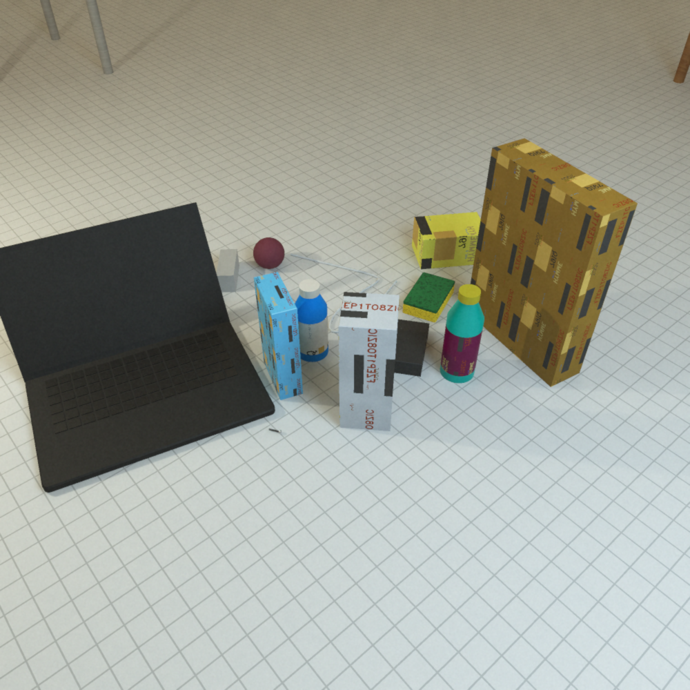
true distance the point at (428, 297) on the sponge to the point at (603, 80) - 116.1 cm
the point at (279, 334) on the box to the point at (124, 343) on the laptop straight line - 29.1 cm
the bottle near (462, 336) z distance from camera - 92.1 cm
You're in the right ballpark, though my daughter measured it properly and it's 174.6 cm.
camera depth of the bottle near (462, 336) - 174.6 cm
